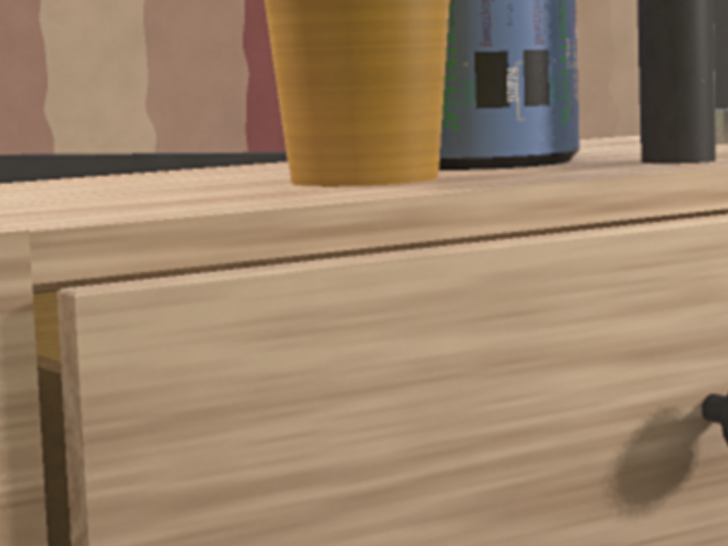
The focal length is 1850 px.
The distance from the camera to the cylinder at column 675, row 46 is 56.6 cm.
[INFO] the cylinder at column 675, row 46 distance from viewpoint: 56.6 cm
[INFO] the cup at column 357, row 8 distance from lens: 51.9 cm
